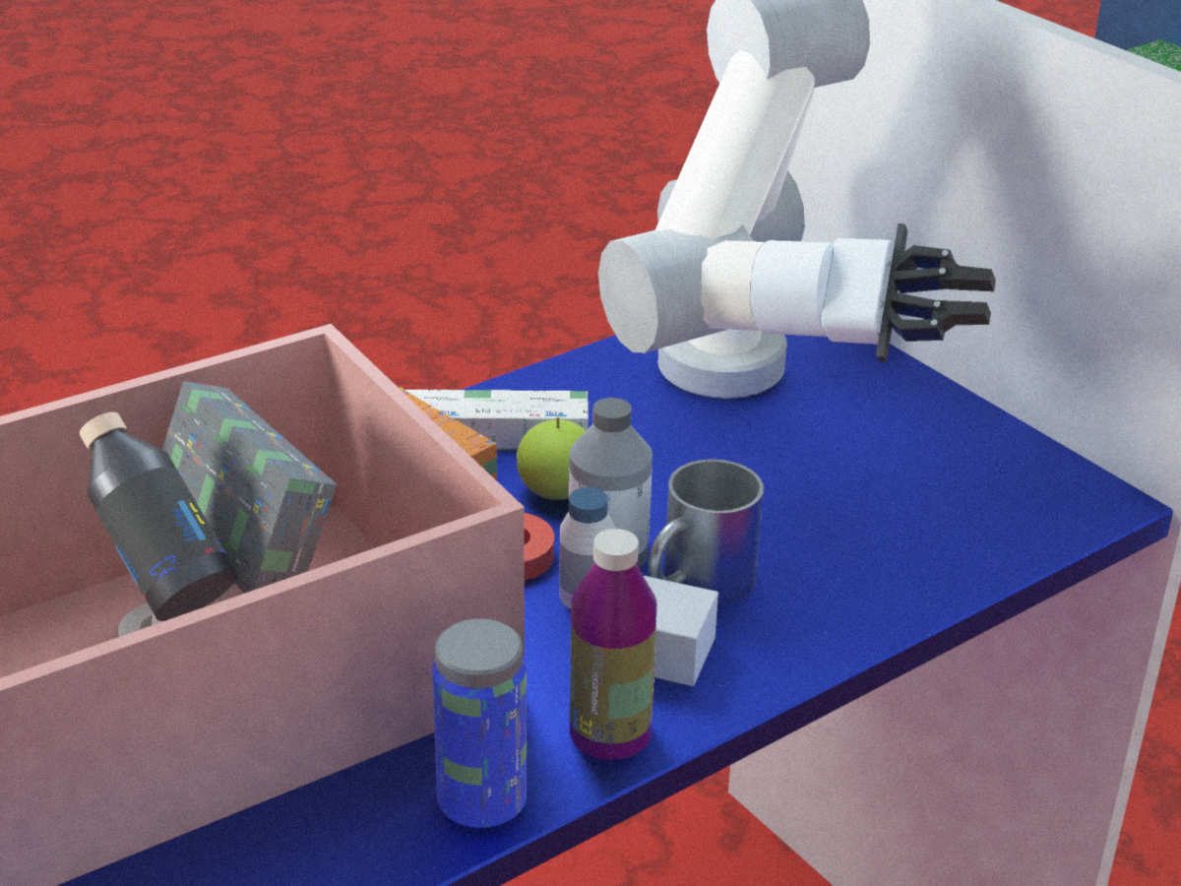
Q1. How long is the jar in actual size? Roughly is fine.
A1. 14 centimeters.

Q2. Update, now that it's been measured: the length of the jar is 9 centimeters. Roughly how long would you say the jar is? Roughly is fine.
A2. 9 centimeters.

